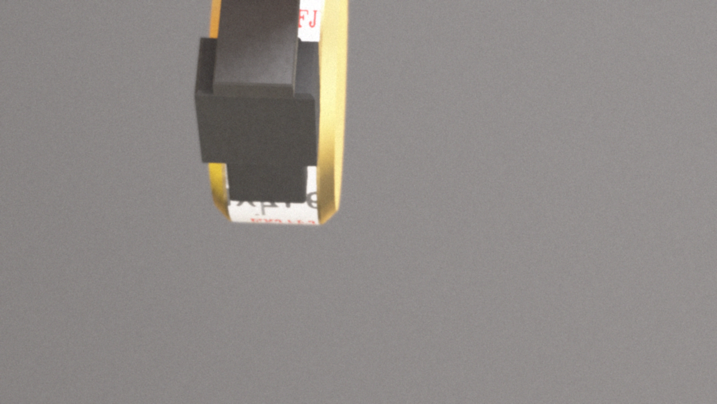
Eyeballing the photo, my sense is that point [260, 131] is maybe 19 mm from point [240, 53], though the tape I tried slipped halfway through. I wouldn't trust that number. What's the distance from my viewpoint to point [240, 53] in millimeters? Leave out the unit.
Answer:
492
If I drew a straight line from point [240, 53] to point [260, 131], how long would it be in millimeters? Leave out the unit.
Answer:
23
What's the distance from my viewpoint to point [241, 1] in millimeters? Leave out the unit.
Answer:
501
